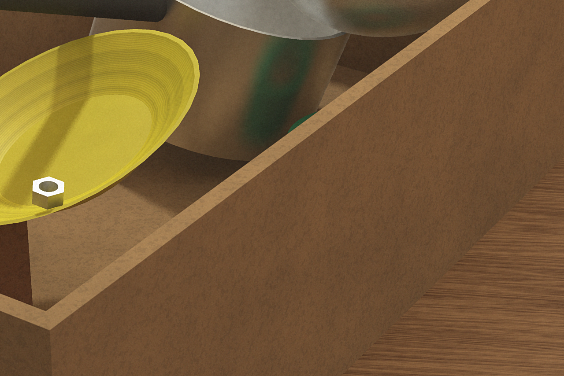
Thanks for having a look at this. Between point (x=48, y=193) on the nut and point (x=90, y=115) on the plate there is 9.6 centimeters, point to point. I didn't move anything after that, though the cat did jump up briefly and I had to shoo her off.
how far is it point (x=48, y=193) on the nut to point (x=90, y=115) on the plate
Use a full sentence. A string stretched from point (x=48, y=193) on the nut to point (x=90, y=115) on the plate would measure 9.6 centimeters.
